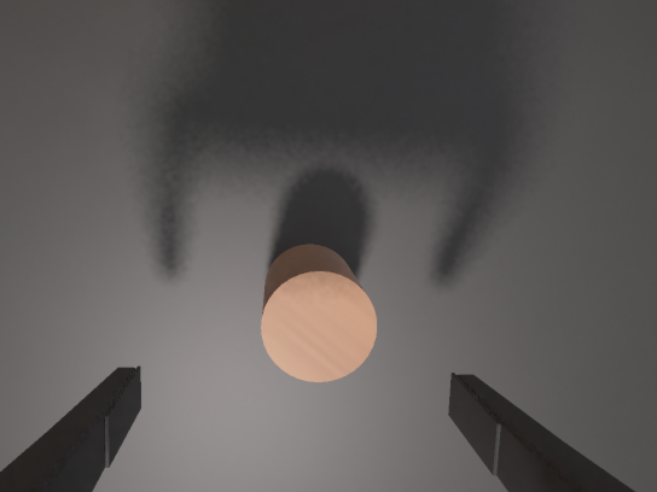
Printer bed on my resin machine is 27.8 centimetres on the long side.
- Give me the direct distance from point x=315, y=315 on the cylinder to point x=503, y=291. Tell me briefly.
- A string stretched from point x=315, y=315 on the cylinder to point x=503, y=291 would measure 9.5 centimetres.
